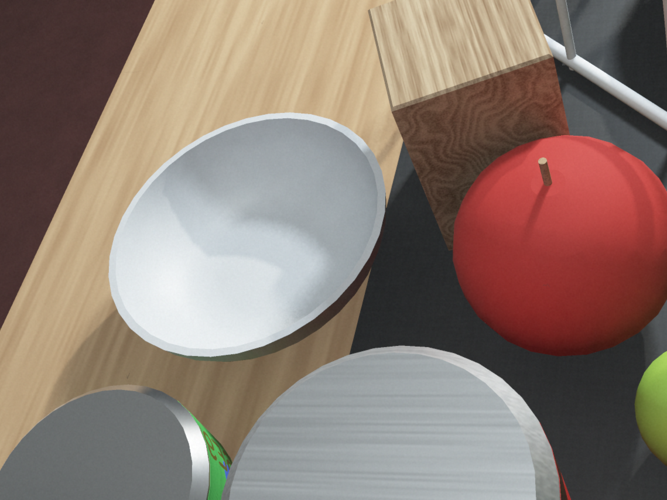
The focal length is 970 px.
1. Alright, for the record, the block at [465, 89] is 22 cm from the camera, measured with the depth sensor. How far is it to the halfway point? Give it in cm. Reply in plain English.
That would be 11 cm.
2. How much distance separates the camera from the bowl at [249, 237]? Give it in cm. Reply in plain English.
In camera coordinates, the bowl at [249, 237] has a depth of 29 cm.
